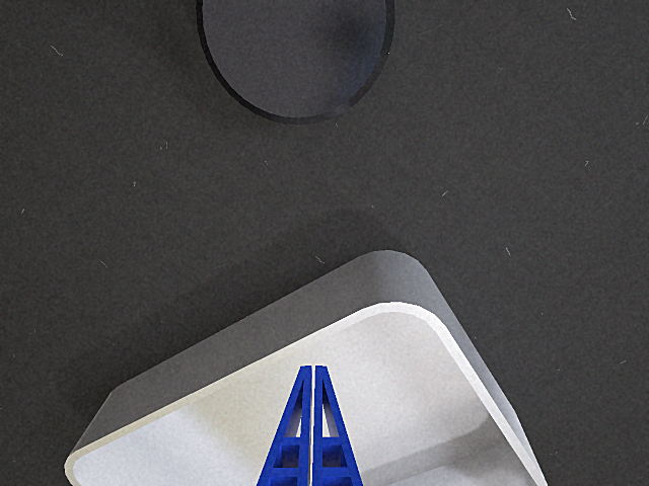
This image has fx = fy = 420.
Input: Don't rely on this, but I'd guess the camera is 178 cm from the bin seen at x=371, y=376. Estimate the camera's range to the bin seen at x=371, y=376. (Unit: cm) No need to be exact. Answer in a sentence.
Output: The range from the camera to the bin seen at x=371, y=376 is 30 cm.
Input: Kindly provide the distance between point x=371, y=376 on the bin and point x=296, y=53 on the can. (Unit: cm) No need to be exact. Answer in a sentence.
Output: The segment joining point x=371, y=376 on the bin and point x=296, y=53 on the can has a length of 22 cm.
